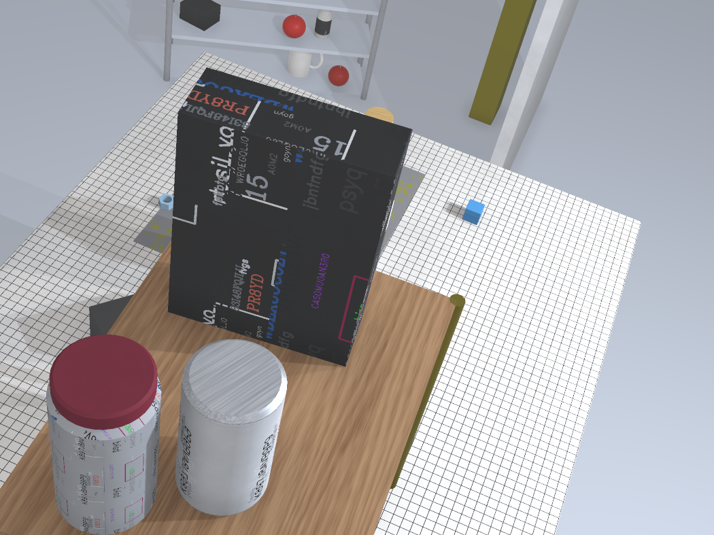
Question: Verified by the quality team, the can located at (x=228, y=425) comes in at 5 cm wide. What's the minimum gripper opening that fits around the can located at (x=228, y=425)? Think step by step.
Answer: Actual size ≈ 5.0 cm (given)
There's nothing to calculate: the width is 5.0 cm.
